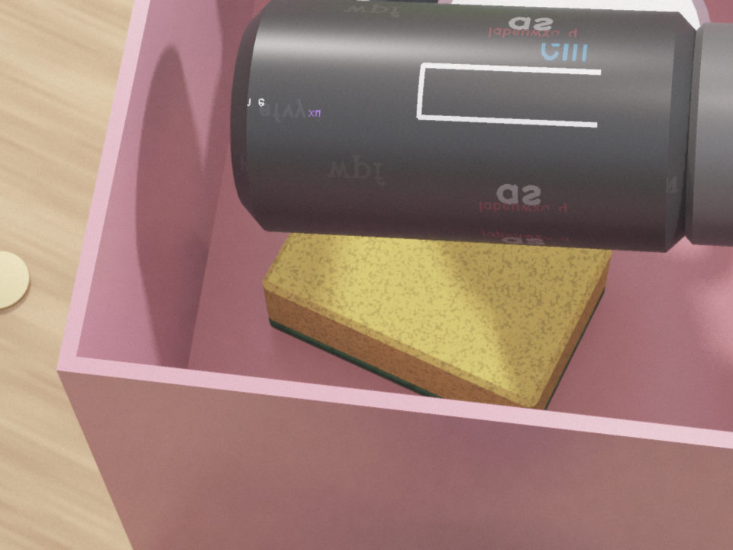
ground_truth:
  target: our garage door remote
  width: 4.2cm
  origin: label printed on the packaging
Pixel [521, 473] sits 55.5cm from the camera.
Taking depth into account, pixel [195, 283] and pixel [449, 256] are 8.9cm apart.
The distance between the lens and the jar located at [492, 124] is 54.4cm.
